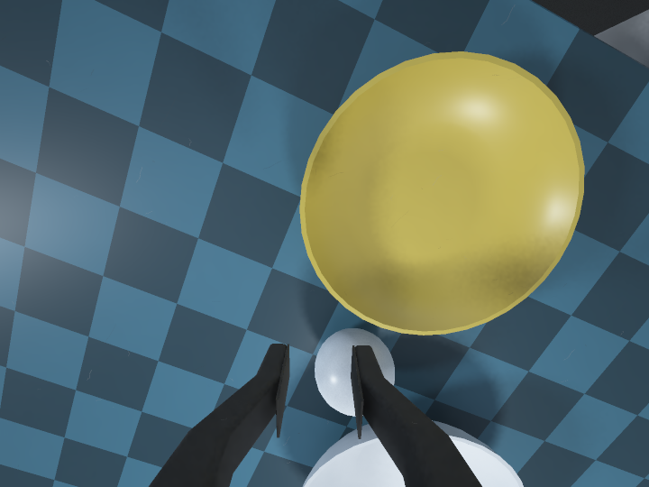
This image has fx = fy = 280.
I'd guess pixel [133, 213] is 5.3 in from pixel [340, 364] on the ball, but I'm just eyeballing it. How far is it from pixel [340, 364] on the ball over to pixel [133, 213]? Straight line: 7 in.
